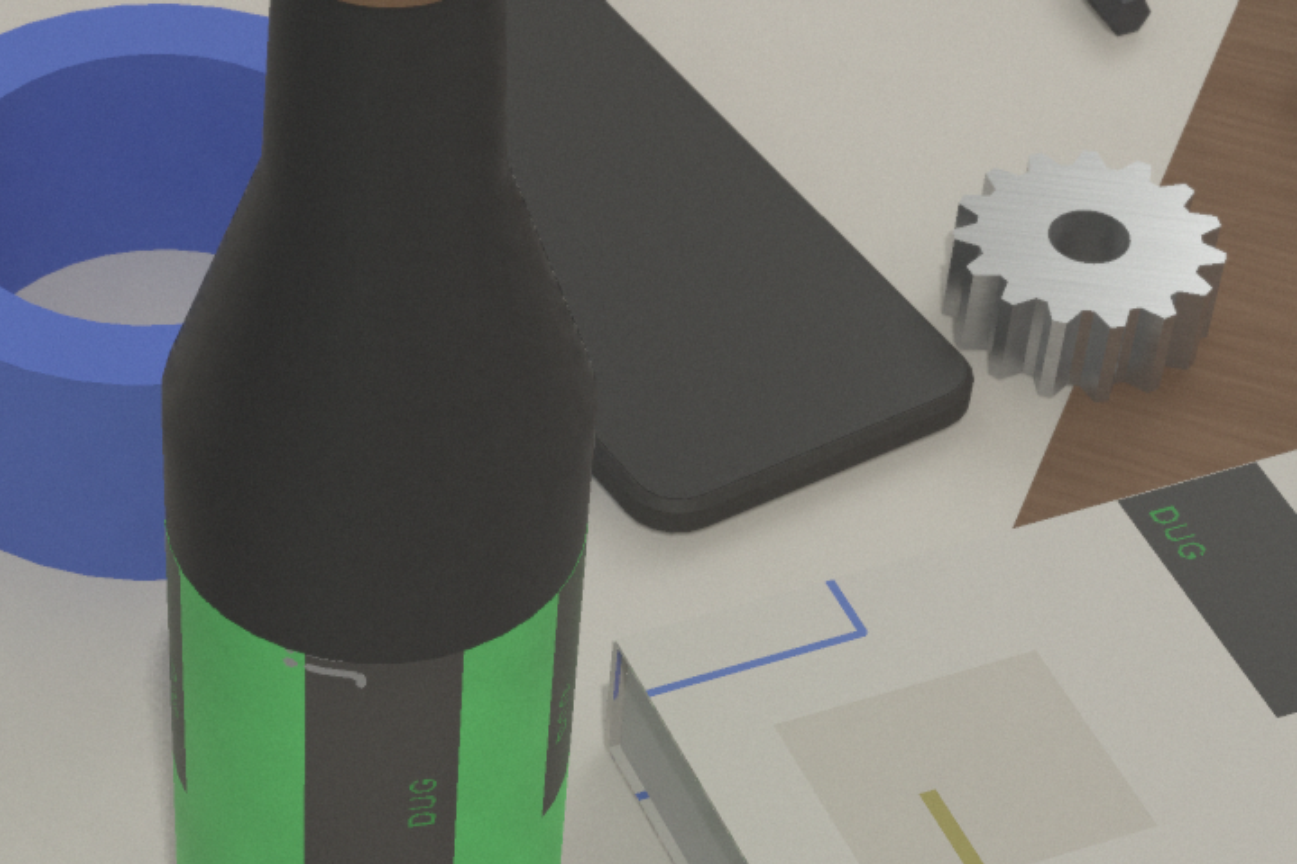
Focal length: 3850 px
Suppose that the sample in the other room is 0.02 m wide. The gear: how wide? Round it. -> 0.05 m.
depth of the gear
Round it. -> 0.72 m.
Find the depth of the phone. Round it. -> 0.74 m.
